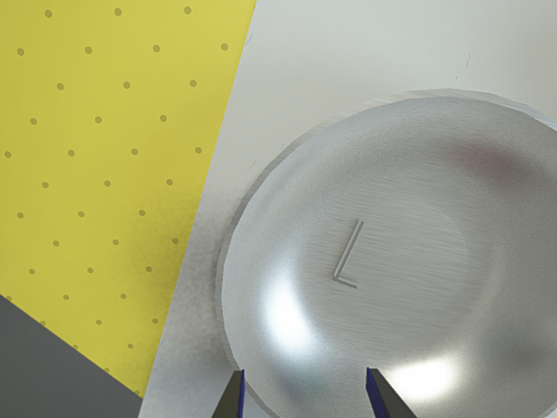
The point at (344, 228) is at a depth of 21 cm.
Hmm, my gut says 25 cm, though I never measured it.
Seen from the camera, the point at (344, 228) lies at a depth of 21 cm.
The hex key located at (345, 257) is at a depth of 21.1 cm.
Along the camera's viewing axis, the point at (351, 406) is 21.9 cm out.
